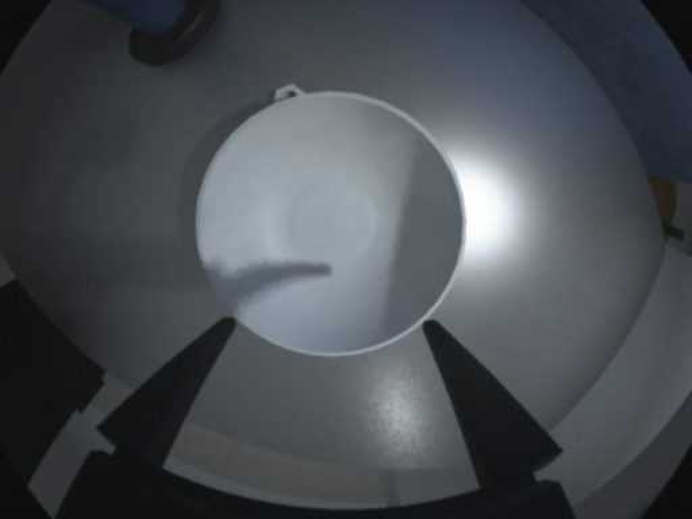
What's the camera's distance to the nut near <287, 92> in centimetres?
13.3
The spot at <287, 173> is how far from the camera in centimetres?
15.1
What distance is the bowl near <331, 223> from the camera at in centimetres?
16.9
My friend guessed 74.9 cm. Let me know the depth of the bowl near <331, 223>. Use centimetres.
16.9
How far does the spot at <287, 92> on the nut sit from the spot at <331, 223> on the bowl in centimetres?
9.8
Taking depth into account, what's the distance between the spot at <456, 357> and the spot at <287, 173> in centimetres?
14.3
